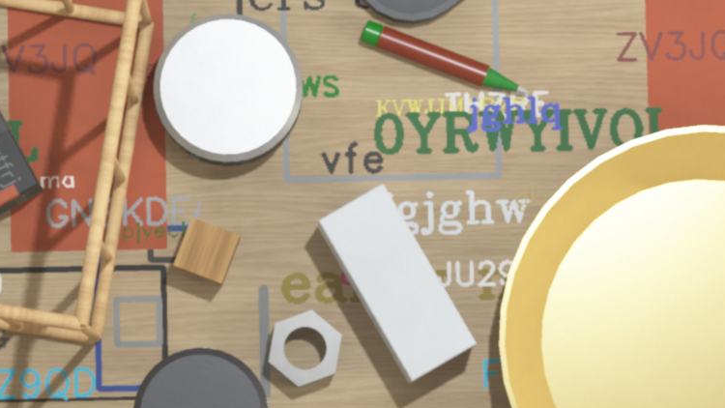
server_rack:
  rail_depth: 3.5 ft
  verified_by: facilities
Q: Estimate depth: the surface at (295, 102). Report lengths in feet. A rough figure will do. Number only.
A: 6
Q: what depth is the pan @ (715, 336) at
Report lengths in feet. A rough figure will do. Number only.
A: 7
